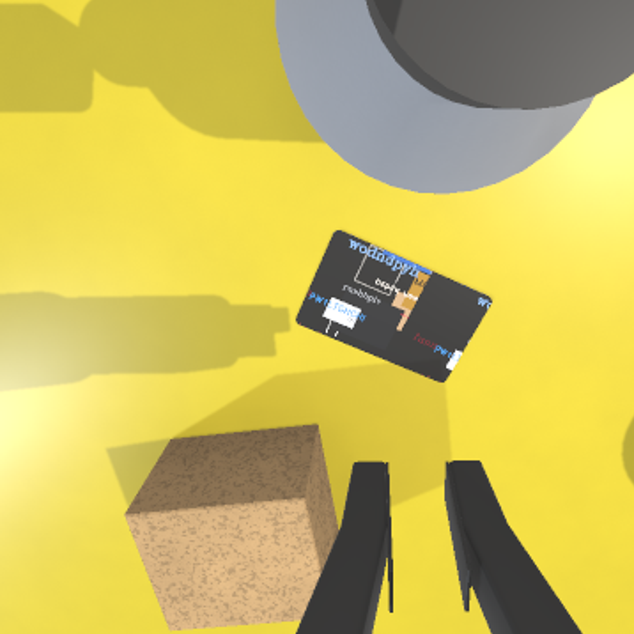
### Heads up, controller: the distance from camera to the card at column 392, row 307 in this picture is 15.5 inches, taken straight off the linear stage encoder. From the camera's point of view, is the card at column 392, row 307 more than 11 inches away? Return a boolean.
True

